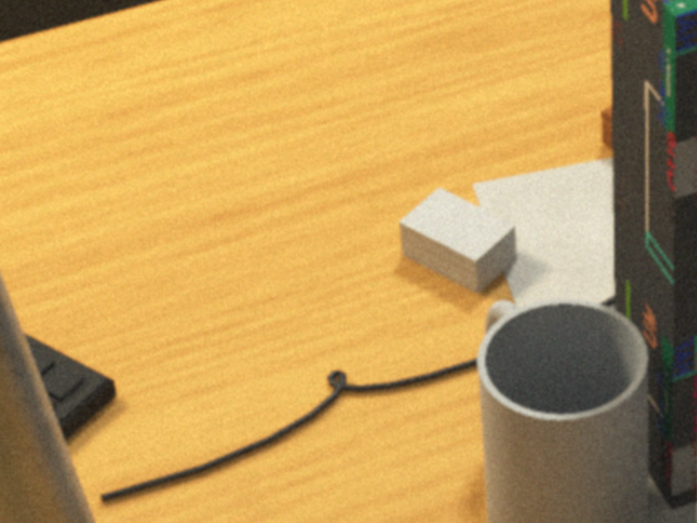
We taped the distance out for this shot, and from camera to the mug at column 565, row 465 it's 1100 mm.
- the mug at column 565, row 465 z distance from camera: 1100 mm
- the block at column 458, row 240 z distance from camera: 1296 mm
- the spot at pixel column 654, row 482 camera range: 1193 mm
